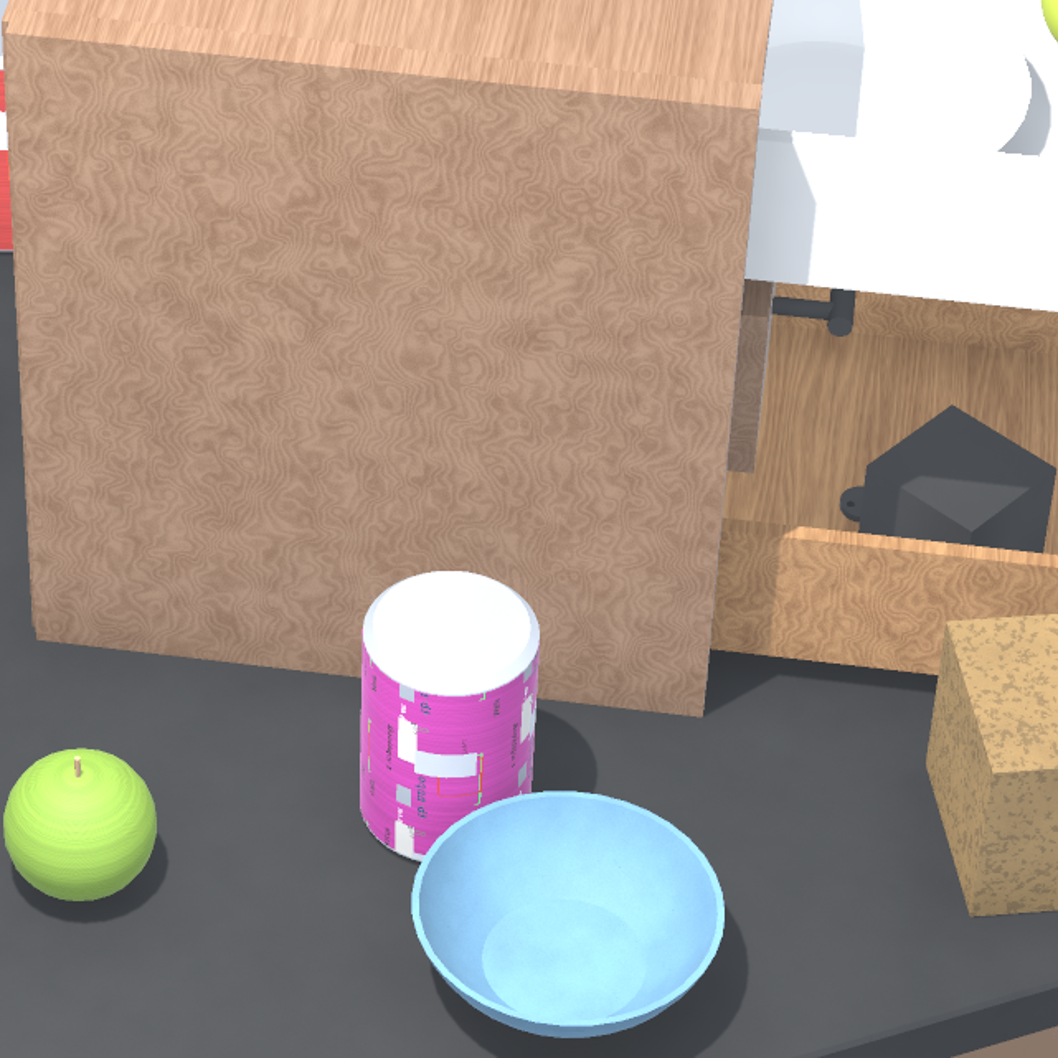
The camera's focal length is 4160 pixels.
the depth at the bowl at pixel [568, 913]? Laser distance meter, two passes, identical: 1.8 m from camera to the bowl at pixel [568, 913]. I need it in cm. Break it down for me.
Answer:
Distance = 180.0 cm (your figure)
So the depth is 180.0 cm.
